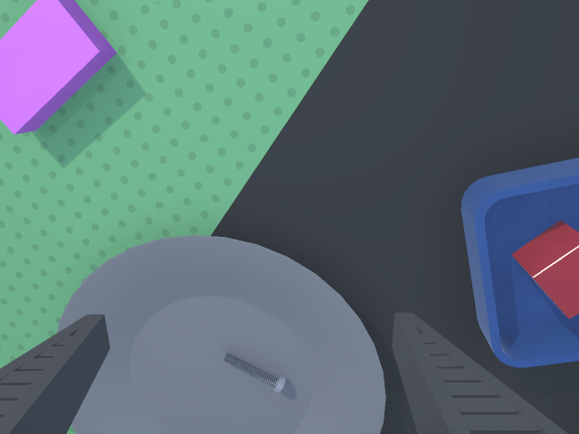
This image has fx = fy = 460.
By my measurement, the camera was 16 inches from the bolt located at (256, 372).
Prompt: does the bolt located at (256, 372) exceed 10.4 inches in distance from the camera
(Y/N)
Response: Y

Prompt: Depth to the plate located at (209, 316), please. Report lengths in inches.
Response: 16

